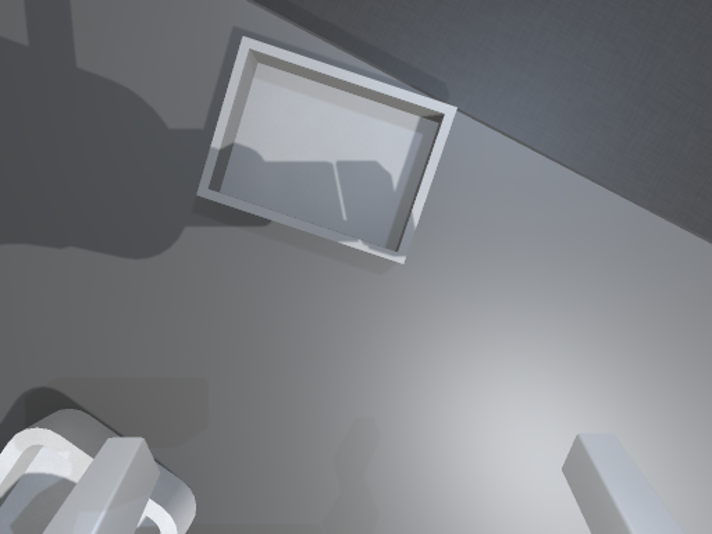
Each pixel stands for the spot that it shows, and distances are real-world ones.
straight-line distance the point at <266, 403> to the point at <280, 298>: 5.2 centimeters
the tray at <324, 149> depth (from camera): 17.7 centimeters
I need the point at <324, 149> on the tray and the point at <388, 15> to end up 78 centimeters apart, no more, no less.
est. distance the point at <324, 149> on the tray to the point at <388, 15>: 74.7 centimeters
